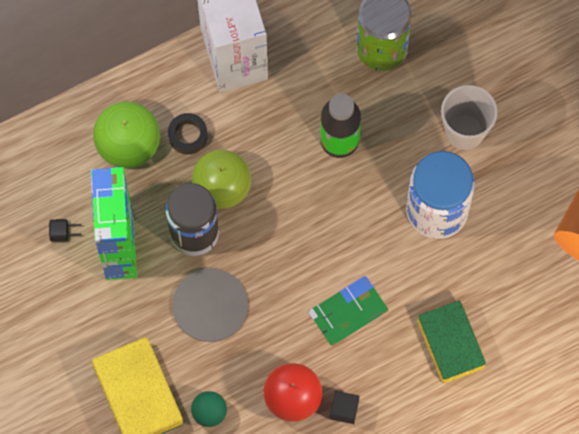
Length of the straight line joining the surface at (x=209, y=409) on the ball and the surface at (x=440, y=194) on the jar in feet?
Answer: about 1.2 ft
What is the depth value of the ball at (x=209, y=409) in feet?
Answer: about 9.6 ft
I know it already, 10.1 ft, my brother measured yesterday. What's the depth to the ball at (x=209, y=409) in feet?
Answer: 10.1 ft
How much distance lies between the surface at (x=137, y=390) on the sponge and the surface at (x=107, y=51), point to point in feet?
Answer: about 3 ft
